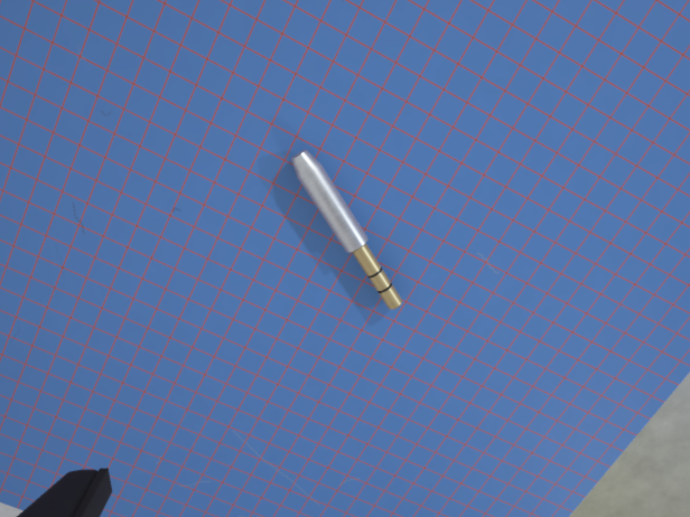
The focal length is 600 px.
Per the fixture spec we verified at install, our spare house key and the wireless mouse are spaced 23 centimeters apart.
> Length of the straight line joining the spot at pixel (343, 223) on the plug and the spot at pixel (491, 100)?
7 centimeters
